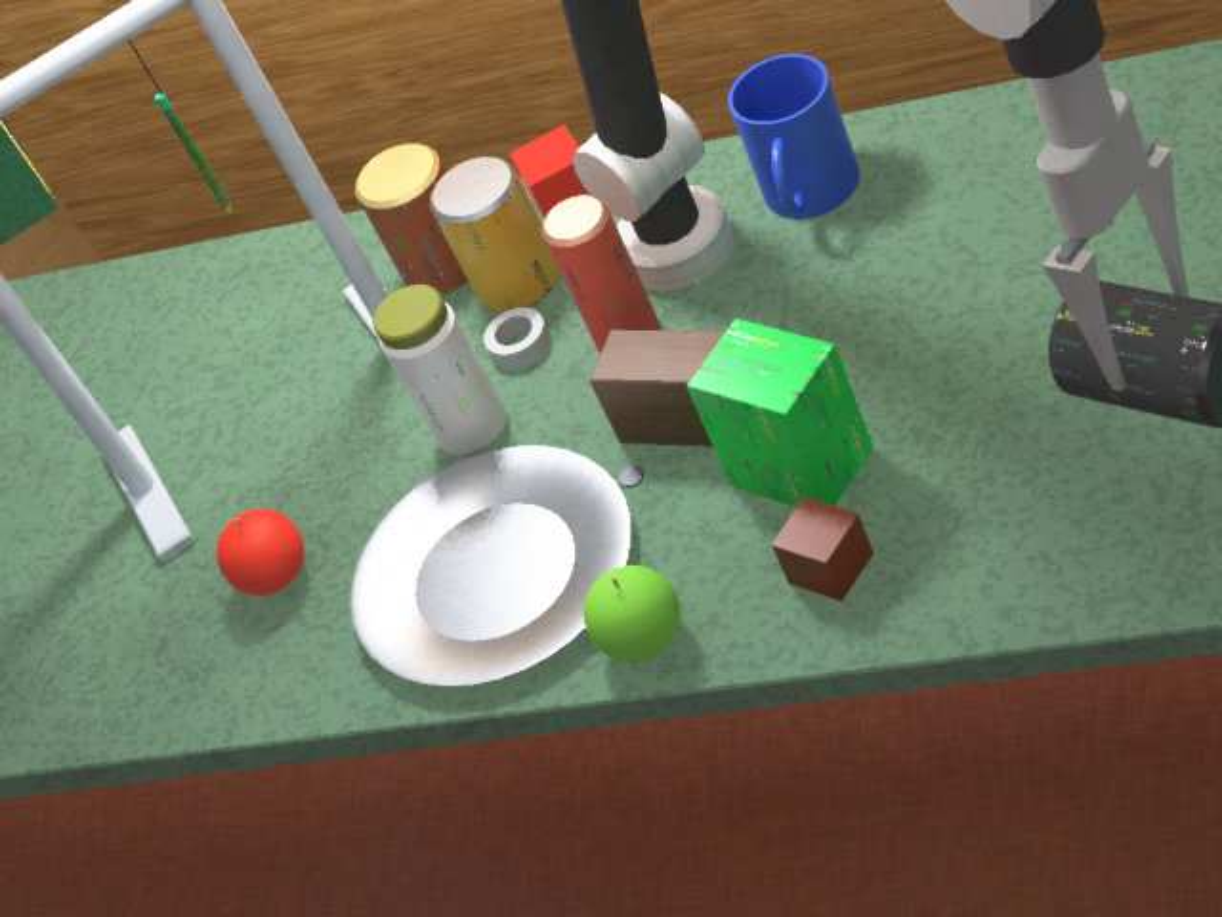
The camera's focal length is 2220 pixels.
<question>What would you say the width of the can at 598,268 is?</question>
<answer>0.05 m</answer>
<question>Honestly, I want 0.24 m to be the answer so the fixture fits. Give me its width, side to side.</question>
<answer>0.05 m</answer>
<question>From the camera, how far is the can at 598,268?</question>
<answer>1.65 m</answer>
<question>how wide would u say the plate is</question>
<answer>0.22 m</answer>
